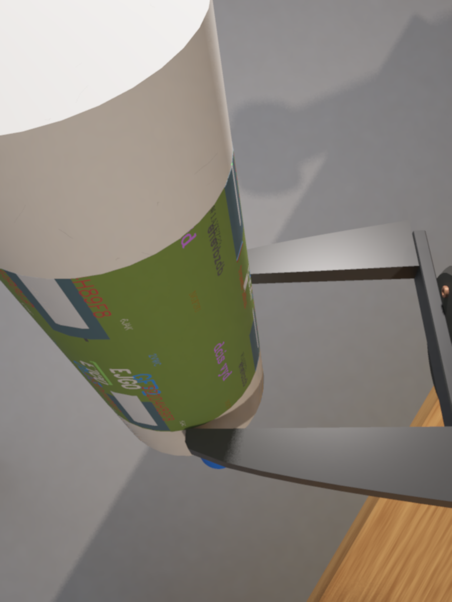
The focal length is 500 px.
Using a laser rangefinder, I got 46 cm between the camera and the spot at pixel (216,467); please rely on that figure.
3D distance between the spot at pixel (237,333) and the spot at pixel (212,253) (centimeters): 6.6
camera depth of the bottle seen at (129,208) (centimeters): 13.9
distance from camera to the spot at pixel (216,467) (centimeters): 46
